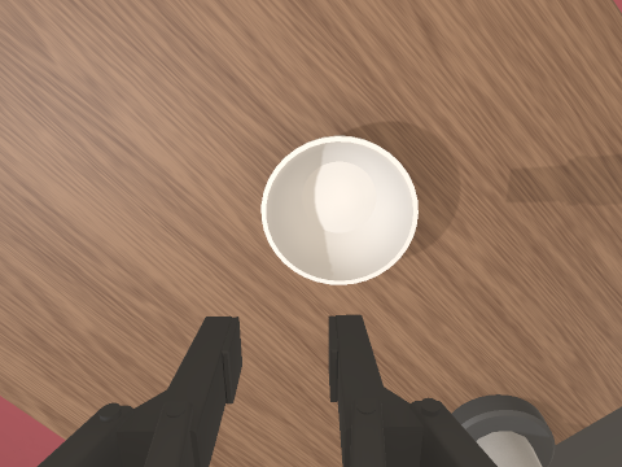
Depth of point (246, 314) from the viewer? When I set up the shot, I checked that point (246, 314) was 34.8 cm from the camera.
34.8 cm

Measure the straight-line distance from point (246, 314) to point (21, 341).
19 cm

